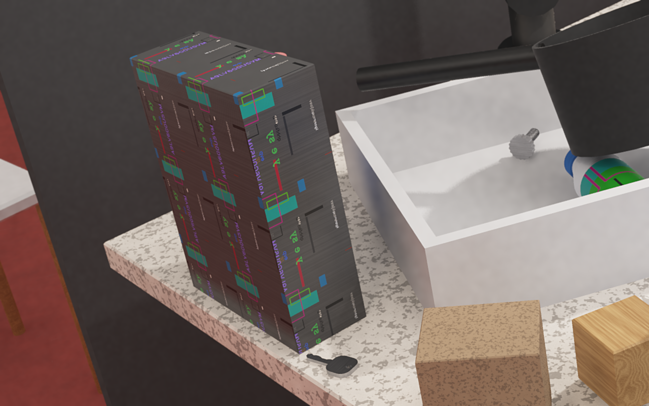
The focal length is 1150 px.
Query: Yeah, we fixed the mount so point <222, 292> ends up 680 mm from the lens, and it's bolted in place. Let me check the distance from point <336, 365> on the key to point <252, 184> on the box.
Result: 105 mm
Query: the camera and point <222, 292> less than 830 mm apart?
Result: yep
